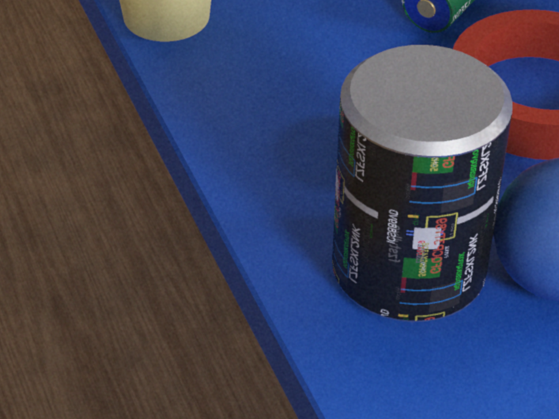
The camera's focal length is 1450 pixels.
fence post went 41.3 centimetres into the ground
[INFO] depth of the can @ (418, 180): 60.4 centimetres
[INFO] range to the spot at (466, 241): 63.7 centimetres
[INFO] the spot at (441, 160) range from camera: 59.6 centimetres
